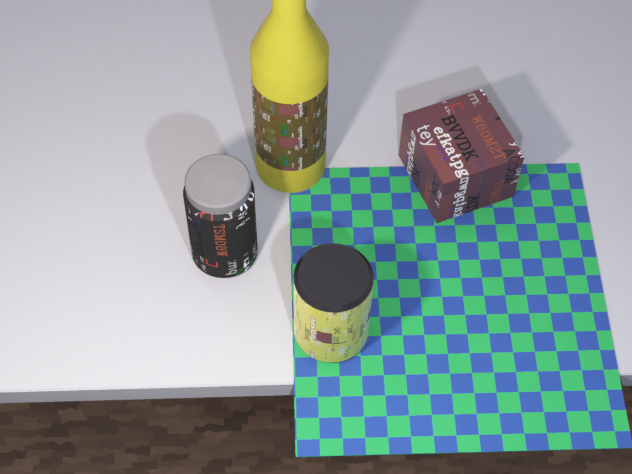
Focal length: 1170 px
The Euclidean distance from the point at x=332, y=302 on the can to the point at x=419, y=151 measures 234 mm.
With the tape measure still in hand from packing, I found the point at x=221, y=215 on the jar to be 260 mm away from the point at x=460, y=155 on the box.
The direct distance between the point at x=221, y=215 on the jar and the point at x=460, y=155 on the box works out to 260 mm.
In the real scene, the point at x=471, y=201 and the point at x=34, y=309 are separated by 461 mm, point to point.
